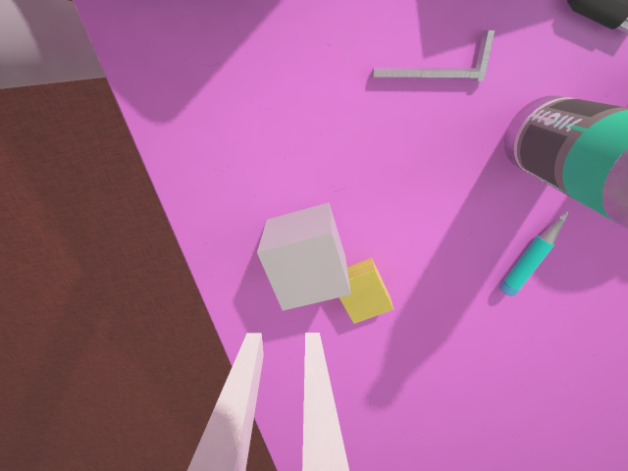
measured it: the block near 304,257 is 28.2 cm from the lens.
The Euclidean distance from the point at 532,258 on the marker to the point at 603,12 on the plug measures 20.4 cm.
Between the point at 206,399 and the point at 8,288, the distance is 115.3 cm.
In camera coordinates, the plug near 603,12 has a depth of 24.4 cm.
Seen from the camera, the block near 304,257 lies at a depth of 28.2 cm.
